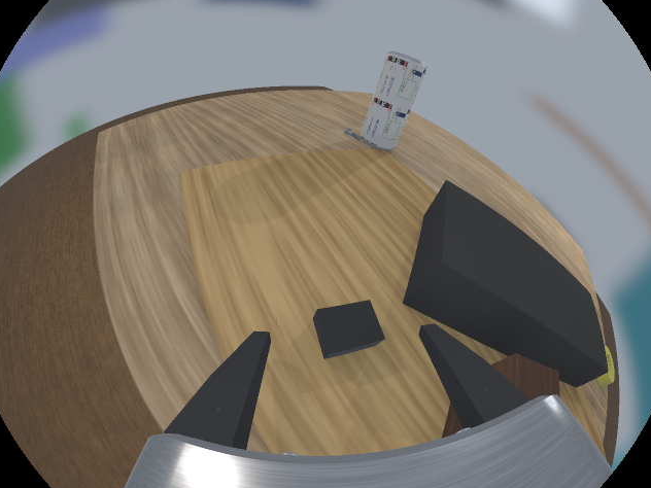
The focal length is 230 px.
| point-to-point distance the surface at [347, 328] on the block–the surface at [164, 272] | 0.11m |
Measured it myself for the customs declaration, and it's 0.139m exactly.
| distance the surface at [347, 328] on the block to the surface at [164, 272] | 0.139m |
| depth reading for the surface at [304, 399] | 0.112m |
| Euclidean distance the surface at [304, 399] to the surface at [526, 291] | 0.184m |
